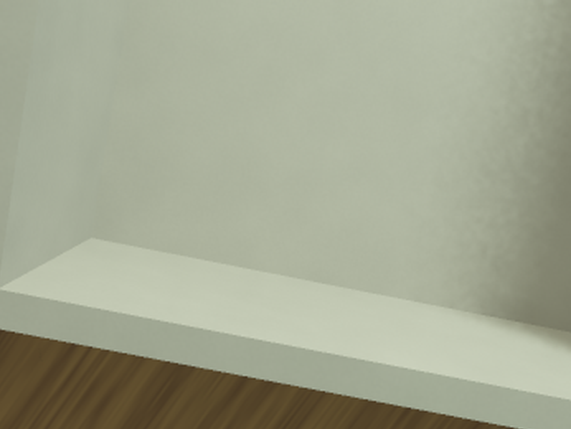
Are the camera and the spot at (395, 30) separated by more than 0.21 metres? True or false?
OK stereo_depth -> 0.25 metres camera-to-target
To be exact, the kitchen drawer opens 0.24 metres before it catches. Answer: true
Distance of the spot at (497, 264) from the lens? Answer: about 0.259 metres
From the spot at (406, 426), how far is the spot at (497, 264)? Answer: about 0.068 metres
